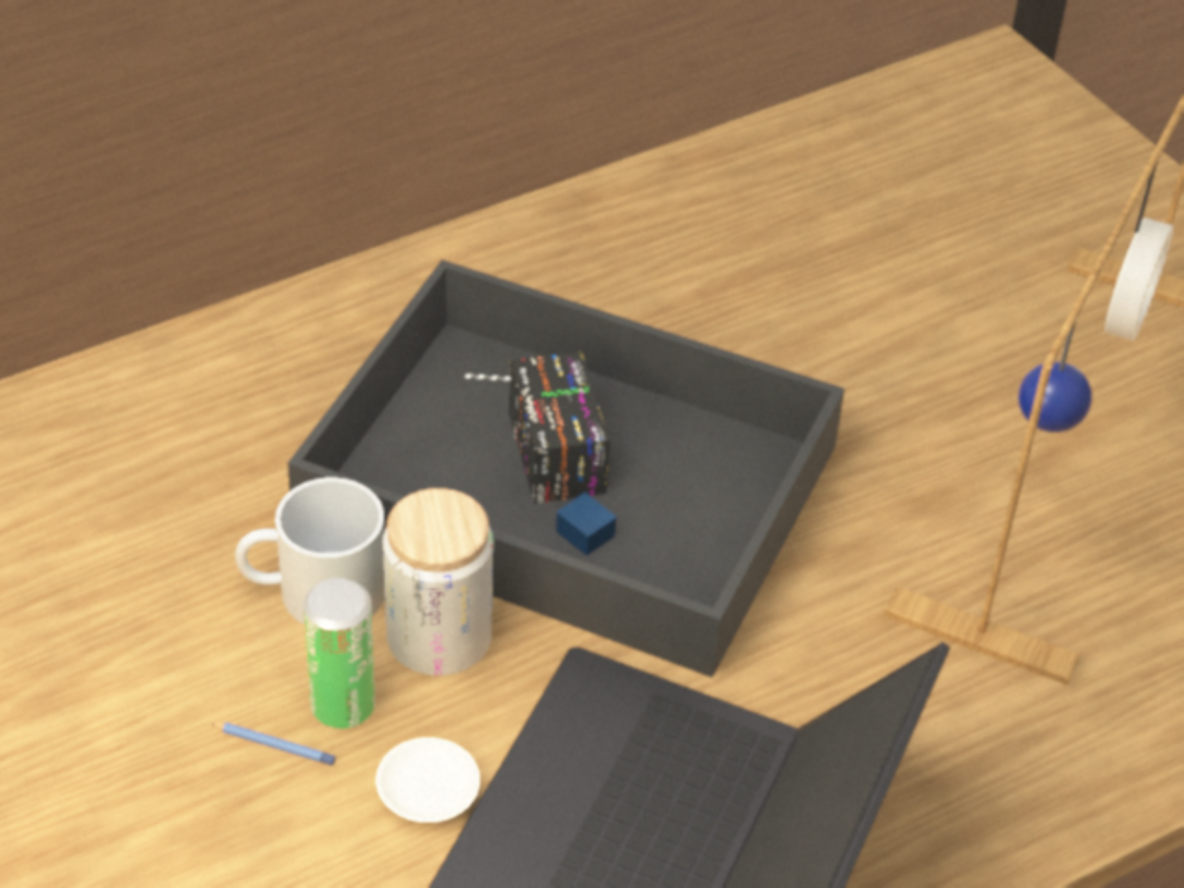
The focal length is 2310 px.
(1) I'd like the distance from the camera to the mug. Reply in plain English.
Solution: The camera is 2 meters from the mug.
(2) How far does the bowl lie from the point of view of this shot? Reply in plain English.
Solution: 1.85 meters or so.
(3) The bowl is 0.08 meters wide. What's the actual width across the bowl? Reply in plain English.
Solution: 0.08 meters wide.
